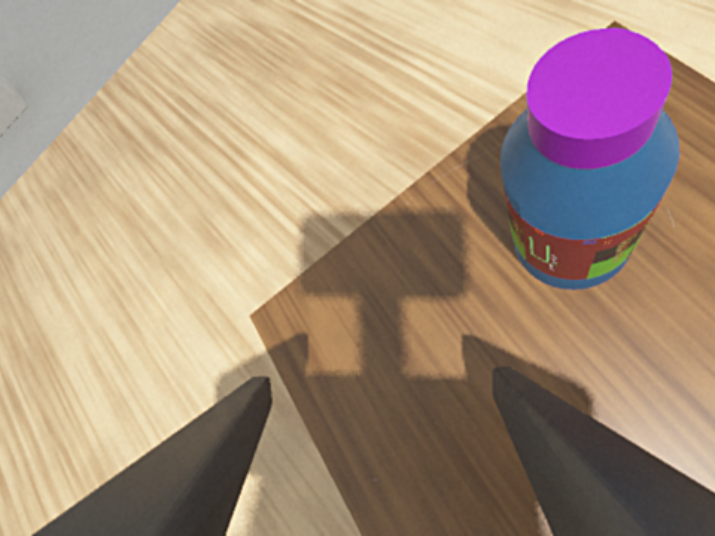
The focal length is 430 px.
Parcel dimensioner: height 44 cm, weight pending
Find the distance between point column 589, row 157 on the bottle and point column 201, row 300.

Roughly 20.8 cm

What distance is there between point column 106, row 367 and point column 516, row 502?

Roughly 22.7 cm

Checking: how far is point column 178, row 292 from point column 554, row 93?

Roughly 22.2 cm

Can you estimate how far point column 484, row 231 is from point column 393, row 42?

Roughly 13.3 cm

